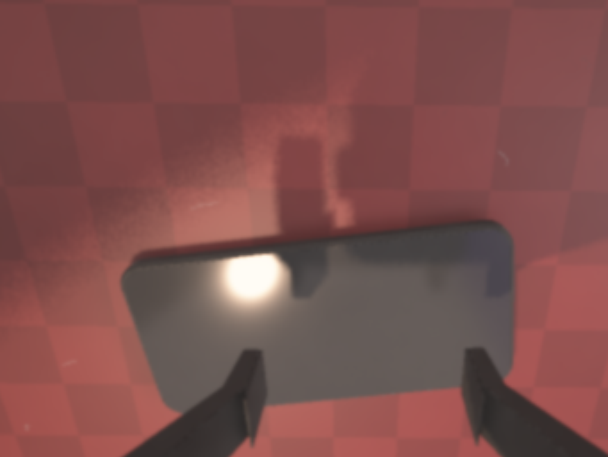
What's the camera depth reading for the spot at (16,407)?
226 mm

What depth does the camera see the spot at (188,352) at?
195 mm

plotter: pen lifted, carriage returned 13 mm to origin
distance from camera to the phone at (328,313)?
181 mm

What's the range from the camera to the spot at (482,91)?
154 mm

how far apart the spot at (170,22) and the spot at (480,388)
150 mm

